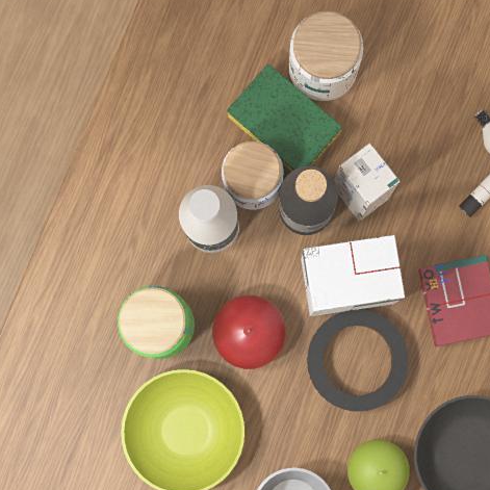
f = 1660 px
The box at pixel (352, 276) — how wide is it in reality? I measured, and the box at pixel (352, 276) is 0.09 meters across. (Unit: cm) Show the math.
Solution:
Real size: about 9.0 cm (given)
No estimate is needed, so the answer is 9.0 cm.
